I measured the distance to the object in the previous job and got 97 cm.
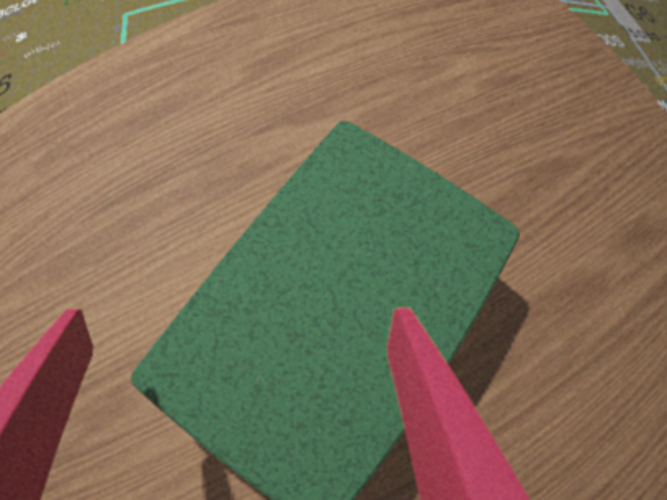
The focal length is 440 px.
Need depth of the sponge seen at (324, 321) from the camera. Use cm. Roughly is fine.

12 cm

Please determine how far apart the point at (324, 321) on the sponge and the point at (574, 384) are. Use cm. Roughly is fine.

11 cm

